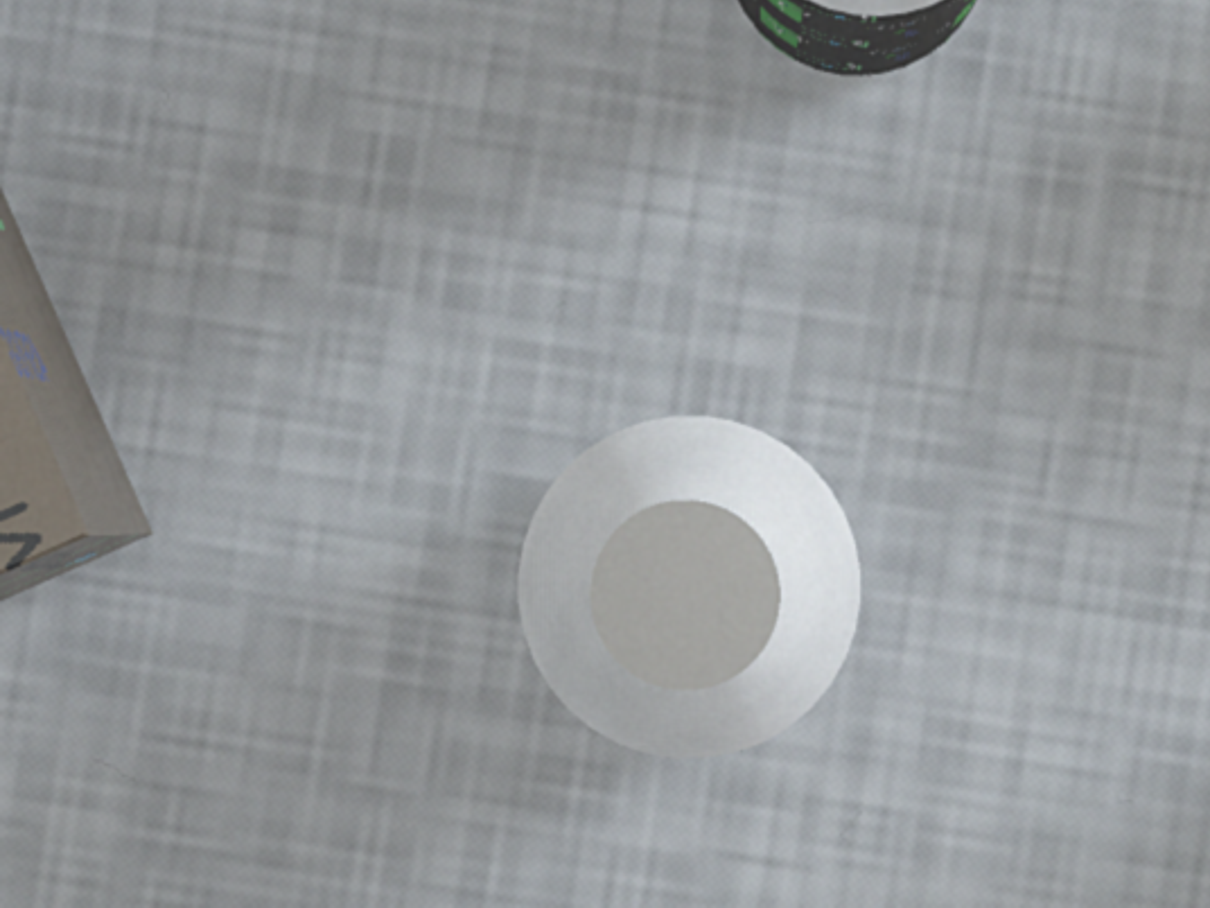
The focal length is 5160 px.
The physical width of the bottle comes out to 5.9 cm.
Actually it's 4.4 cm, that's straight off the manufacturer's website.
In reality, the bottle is 4.4 cm wide.
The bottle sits 60.5 cm from the camera.
